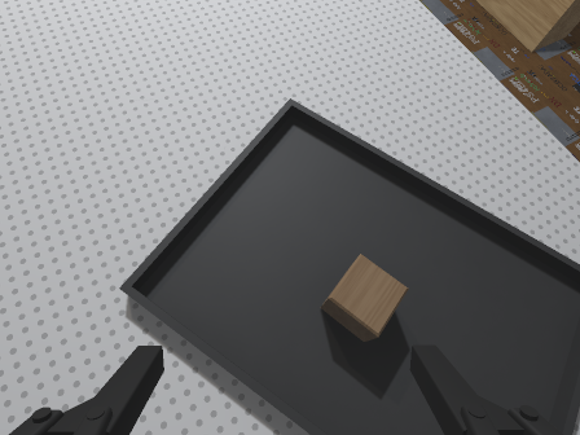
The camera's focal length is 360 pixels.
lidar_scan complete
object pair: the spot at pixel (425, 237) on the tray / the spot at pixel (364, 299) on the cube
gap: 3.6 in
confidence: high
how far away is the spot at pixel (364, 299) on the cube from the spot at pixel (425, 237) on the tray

3.6 in

